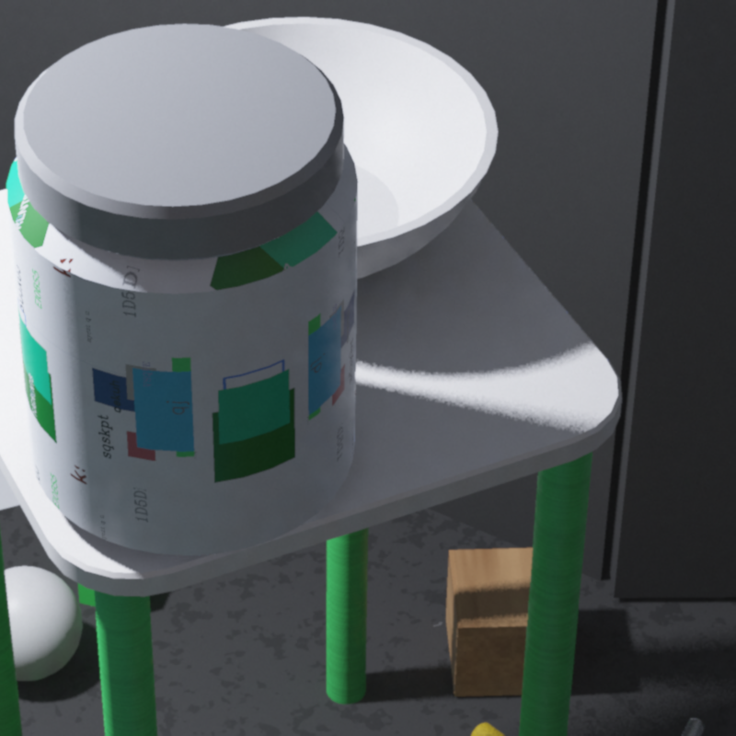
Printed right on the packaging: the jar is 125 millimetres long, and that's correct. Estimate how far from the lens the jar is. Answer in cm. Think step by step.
Real size ≈ 12.5 cm, as given
Endpoints: (182, 24), (182, 555)
Apparent size = 555 - 24 = 531 px
Focal length ≈ 2680 px
Distance from the camera = focal length * real size / apparent size = 2680 * 12.5 / 531 = 63.1 cm
